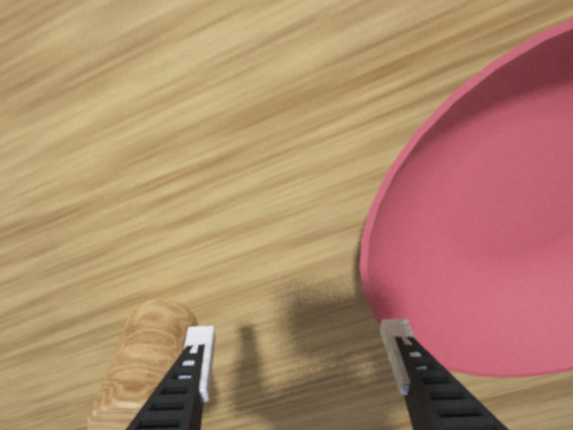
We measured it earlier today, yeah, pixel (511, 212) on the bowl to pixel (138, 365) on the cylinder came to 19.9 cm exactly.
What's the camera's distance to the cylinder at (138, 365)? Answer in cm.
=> 18.4
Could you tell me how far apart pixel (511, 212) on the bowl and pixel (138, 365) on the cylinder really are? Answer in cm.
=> 19.9
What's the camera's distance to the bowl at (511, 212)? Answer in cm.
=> 20
